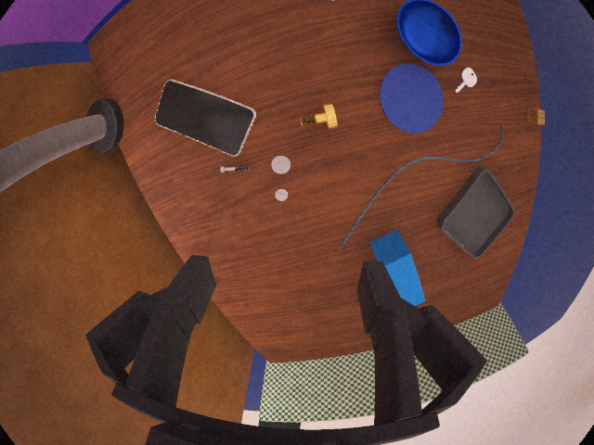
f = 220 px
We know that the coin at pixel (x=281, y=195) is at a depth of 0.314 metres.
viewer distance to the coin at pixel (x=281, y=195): 0.314 metres
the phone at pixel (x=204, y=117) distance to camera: 0.253 metres
